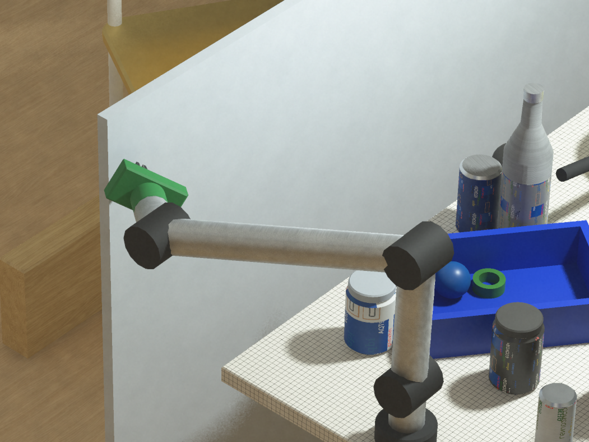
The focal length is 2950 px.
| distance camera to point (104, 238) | 14.4 feet |
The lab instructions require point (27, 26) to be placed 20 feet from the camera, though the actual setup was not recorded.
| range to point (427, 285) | 13.2 feet |
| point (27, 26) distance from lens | 21.7 feet |
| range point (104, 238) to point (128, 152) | 0.5 feet |
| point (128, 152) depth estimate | 14.2 feet |
